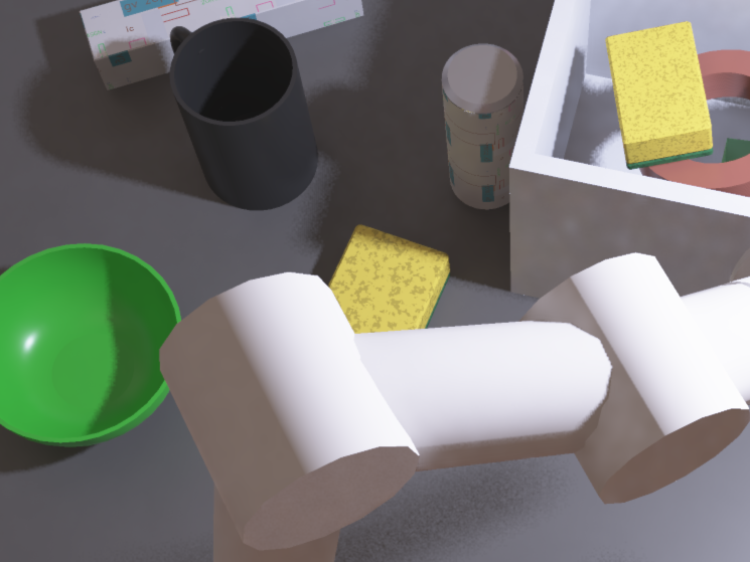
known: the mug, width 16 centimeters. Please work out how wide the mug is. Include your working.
Real size = 16.0 cm (as stated)
Answer: 16.0 cm
